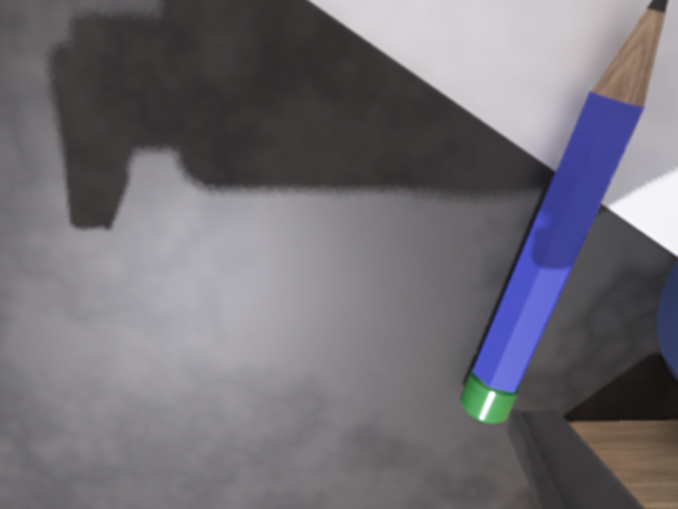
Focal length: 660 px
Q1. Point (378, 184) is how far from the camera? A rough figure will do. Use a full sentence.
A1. The depth at point (378, 184) is 13 cm.

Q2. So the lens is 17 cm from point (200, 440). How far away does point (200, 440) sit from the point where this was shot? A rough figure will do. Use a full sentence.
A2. In camera coordinates, point (200, 440) has a depth of 17 cm.

